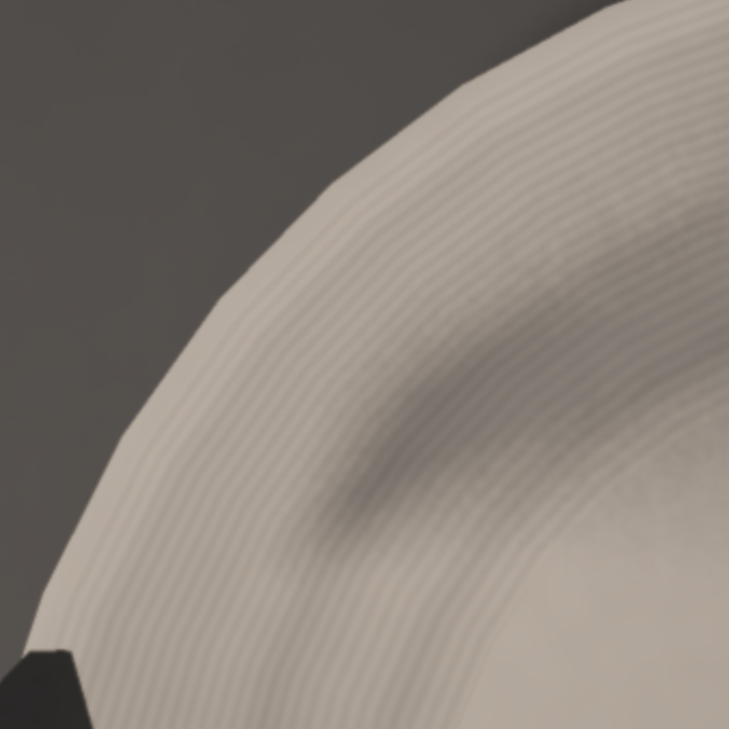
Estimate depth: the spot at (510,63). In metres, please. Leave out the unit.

0.145

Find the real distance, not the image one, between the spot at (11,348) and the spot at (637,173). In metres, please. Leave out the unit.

0.108

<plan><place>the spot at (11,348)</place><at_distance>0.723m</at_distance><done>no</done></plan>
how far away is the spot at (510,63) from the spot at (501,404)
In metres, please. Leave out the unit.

0.049

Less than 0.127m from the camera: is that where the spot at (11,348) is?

No

